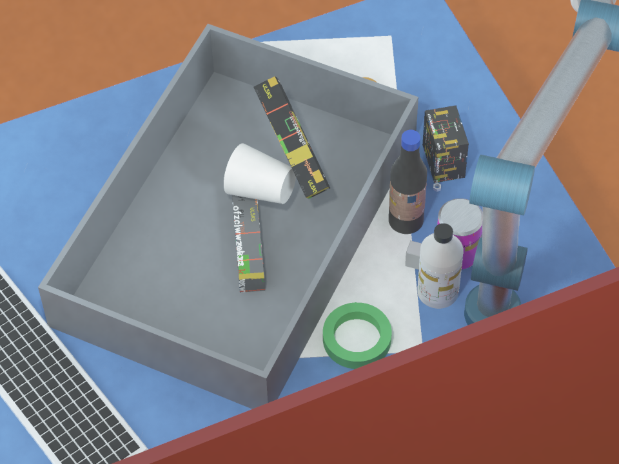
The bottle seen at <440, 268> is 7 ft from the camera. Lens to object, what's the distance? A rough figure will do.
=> 7 ft.
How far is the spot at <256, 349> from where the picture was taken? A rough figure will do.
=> 7 ft.
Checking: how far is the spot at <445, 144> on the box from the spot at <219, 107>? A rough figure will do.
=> 1 ft.
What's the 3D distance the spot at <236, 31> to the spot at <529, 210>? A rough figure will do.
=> 3 ft.
